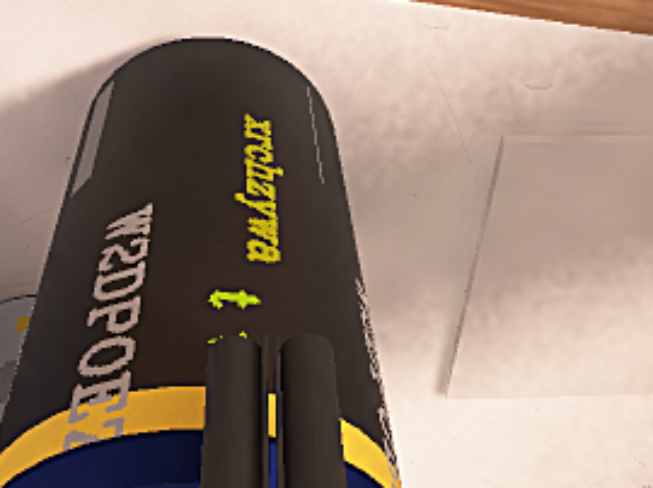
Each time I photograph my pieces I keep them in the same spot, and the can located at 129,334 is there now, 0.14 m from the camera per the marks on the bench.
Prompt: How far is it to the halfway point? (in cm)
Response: That would be 7 cm.

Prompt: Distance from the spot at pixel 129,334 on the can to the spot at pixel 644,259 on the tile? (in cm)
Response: Measured in 3D, the distance from the spot at pixel 644,259 on the tile to the spot at pixel 129,334 on the can is 22.6 cm.

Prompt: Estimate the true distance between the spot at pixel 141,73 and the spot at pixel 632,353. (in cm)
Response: The 3D distance between the spot at pixel 141,73 and the spot at pixel 632,353 comes to 23.6 cm.

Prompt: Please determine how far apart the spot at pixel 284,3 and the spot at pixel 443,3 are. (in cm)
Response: A straight line from the spot at pixel 284,3 to the spot at pixel 443,3 would be 4.8 cm long.

